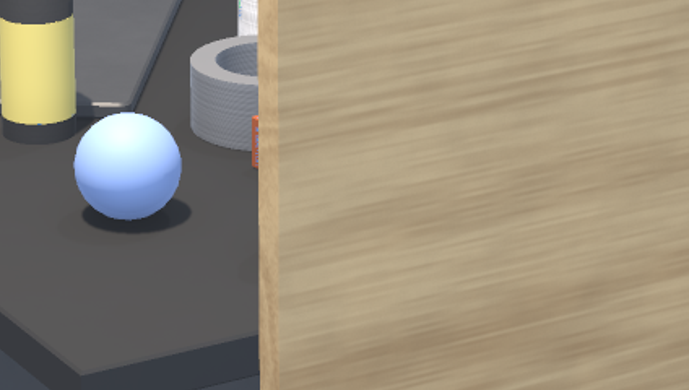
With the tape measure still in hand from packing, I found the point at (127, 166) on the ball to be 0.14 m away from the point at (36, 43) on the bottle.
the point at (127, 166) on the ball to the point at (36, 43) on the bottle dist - 0.14 m
